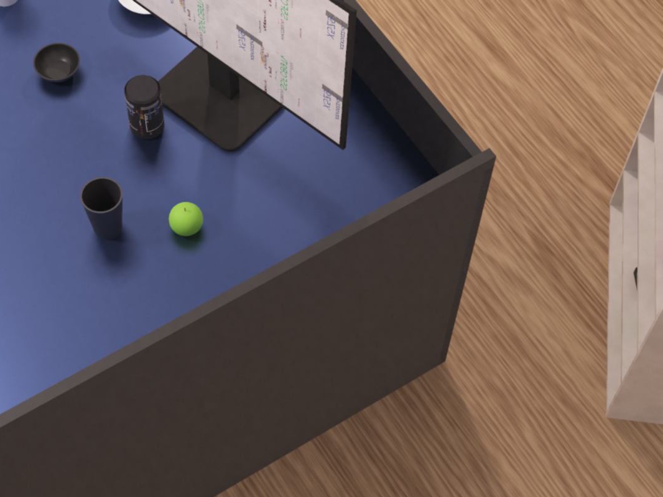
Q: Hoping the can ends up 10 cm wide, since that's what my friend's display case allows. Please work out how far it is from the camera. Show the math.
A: True size ≈ 6.4 cm
Opposite edges: (127, 109), (161, 105)
Apparent size = √((161 - 127)² + (109 - 105)²) = 34 px
Focal length ≈ 1400 px
Distance from the camera = focal length × true size / apparent size = 1400 × 6.4 / 34 = 263.5 cm
